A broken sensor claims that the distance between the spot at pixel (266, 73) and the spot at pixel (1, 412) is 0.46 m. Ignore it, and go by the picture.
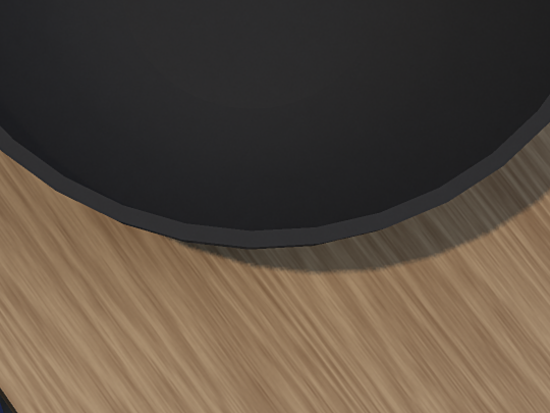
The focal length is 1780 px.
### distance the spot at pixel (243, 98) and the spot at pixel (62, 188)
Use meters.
0.069 m

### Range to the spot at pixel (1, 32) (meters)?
0.356 m

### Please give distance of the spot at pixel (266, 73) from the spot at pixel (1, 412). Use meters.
0.315 m

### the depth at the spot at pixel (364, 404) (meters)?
0.361 m

